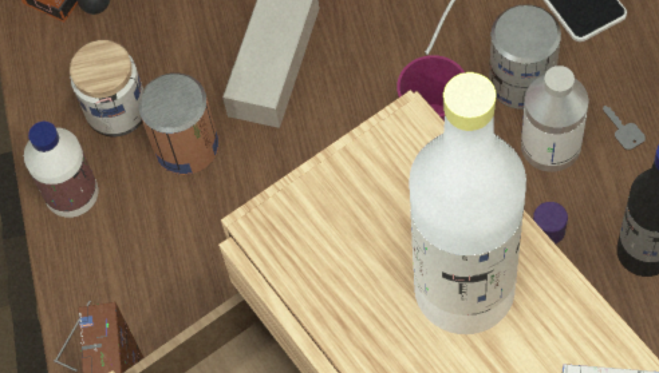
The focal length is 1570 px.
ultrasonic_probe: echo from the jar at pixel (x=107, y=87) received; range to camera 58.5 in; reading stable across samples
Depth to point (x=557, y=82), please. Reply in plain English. It's 55.6 in away.
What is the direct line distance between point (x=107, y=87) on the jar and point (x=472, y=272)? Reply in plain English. 25.1 in
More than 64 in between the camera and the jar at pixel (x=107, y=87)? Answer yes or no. No
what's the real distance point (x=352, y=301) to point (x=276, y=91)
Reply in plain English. I get 20.2 in.
